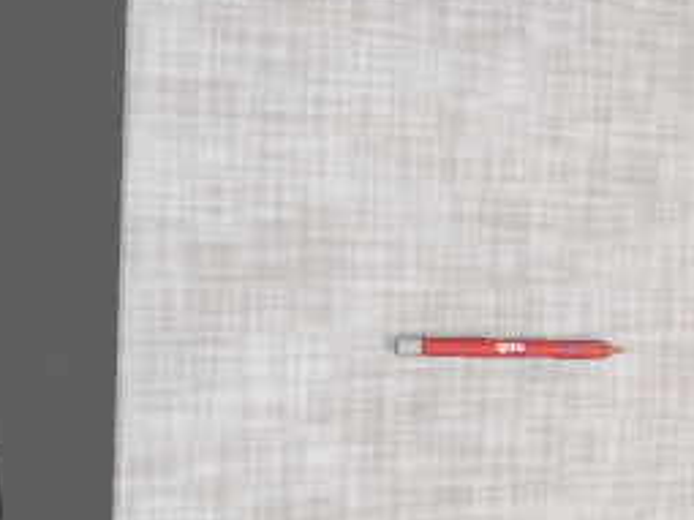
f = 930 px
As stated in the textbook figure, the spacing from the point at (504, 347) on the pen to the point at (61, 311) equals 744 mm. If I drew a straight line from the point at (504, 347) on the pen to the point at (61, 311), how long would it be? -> 744 mm
